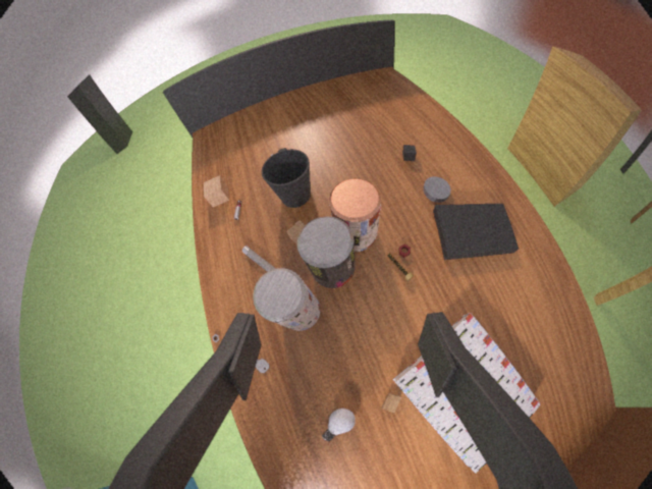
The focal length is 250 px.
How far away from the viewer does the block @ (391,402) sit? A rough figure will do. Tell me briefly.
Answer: The camera is separated from the block @ (391,402) by 30 centimetres.
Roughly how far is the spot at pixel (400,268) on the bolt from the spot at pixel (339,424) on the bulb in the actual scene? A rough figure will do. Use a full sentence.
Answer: From the spot at pixel (400,268) on the bolt to the spot at pixel (339,424) on the bulb it is 26 centimetres.
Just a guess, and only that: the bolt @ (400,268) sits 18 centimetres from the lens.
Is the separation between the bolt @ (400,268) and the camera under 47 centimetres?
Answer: Yes.
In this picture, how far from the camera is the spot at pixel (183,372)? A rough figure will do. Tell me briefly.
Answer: The depth of the spot at pixel (183,372) is 105 centimetres.
